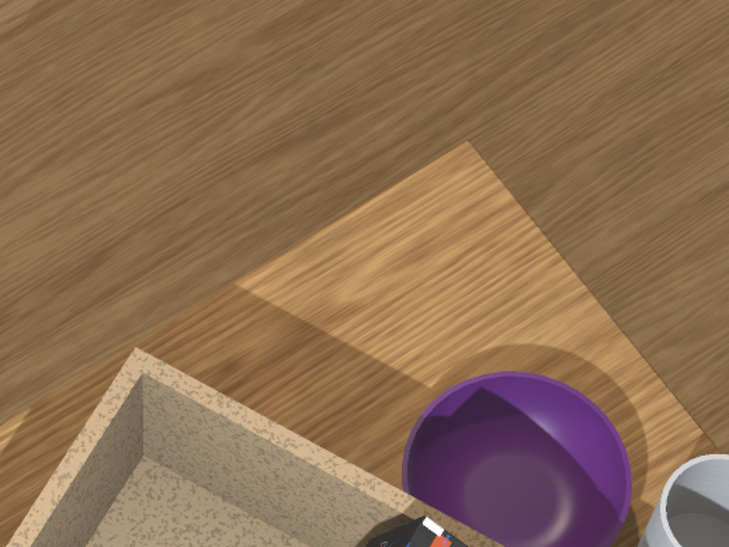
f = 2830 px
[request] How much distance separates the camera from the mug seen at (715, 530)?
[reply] 5 feet
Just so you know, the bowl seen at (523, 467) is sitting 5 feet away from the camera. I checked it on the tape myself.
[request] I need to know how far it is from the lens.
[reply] 5 feet
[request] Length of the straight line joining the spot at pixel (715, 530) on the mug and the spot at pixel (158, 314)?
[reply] 3 feet
